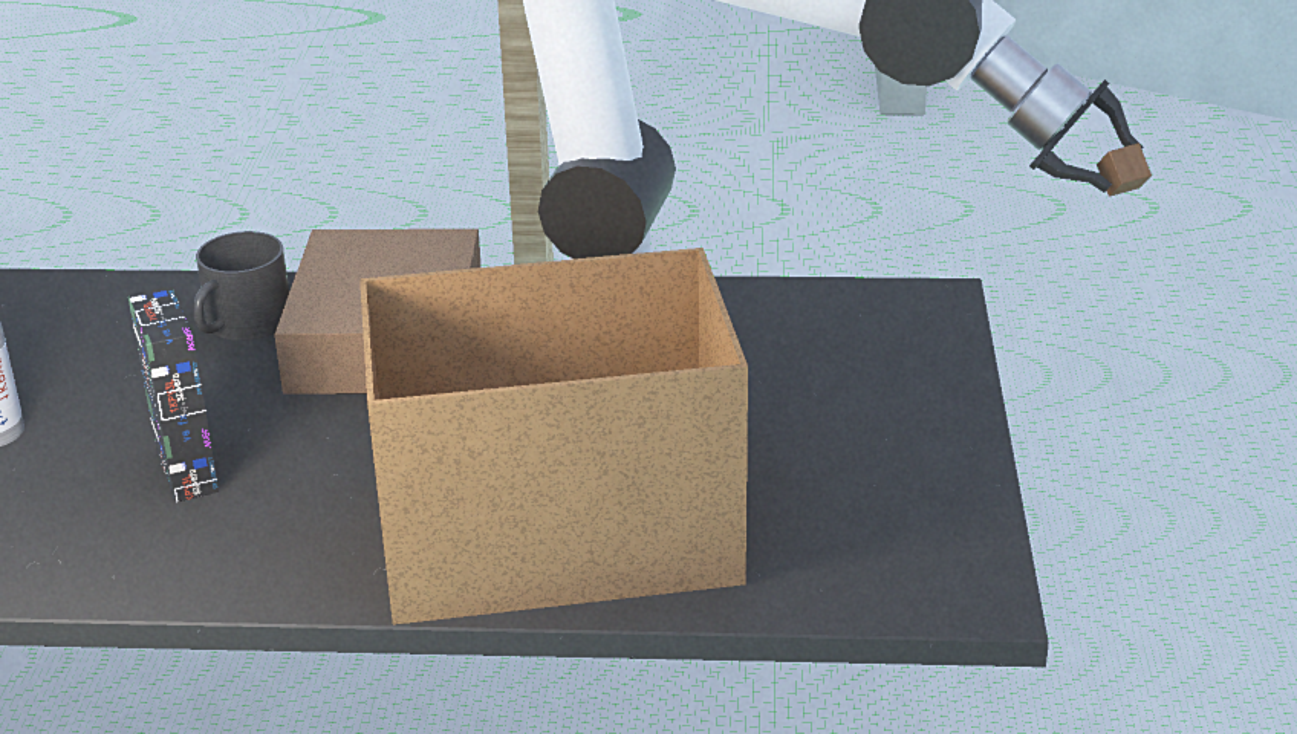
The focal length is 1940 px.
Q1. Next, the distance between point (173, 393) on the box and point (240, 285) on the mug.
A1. 0.28m

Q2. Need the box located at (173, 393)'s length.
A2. 0.19m

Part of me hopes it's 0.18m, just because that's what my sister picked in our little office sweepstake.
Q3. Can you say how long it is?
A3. 0.19m

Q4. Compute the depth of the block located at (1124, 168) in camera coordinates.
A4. 1.73m

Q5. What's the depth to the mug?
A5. 1.98m

